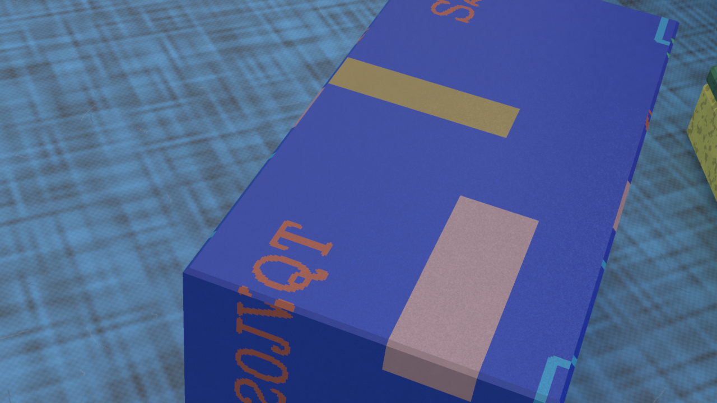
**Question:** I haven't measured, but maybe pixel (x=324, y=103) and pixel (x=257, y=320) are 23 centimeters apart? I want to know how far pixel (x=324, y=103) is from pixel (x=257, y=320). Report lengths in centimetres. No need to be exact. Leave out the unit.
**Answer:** 6

